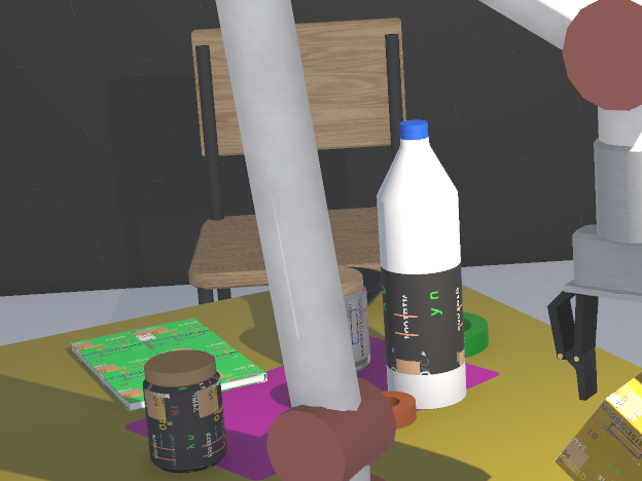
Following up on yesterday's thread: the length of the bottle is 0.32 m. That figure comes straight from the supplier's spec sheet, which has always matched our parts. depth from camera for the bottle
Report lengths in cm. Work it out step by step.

Real span = 32.0 cm (your figure)
Edges: (413, 120), (429, 408)
Span in the image = √((429 − 413)² + (408 − 120)²) = 288 px
Focal length ≈ 1520 px
Depth = focal length × real span / span in the image = 1520 × 32.0 / 288 = 168.9 cm
